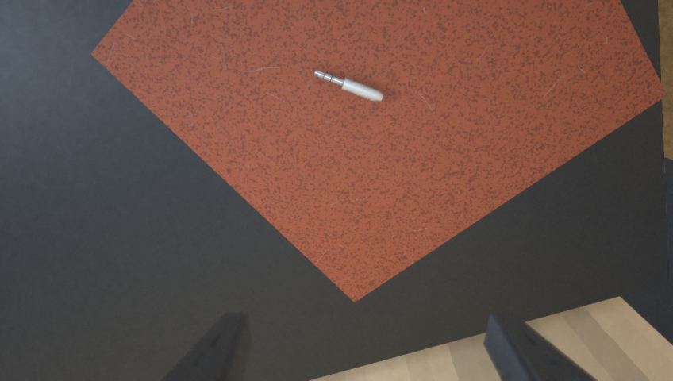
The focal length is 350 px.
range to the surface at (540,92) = 35 cm.
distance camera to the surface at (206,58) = 34 cm.
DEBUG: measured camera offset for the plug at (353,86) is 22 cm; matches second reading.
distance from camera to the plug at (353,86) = 22 cm.
